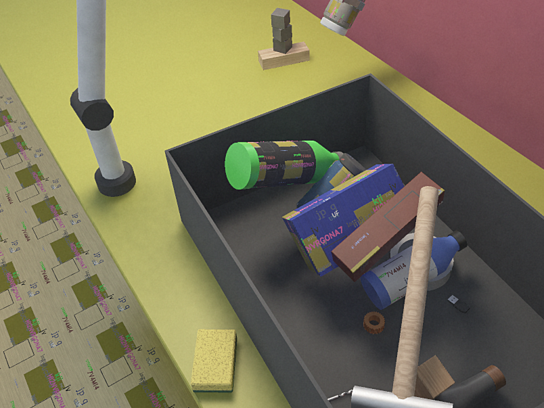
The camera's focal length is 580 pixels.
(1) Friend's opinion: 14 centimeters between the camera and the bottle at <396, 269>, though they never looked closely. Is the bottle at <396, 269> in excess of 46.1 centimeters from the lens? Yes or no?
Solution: Yes
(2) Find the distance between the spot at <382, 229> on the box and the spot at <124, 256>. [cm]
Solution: 45.5 centimeters
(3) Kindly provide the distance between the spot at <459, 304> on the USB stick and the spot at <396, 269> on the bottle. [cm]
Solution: 12.2 centimeters
